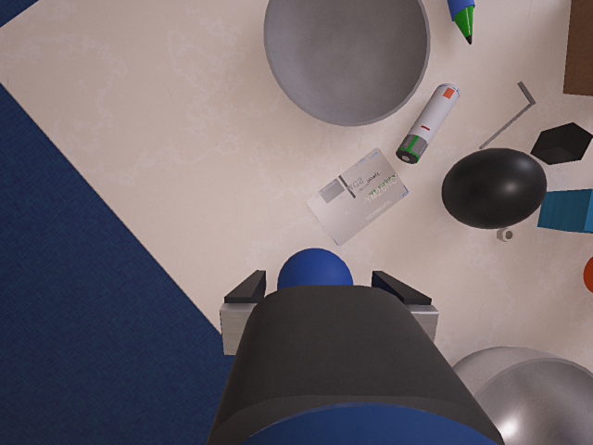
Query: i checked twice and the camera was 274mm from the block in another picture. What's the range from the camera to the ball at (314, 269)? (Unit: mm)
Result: 163
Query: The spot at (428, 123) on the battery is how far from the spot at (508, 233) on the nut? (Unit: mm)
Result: 141
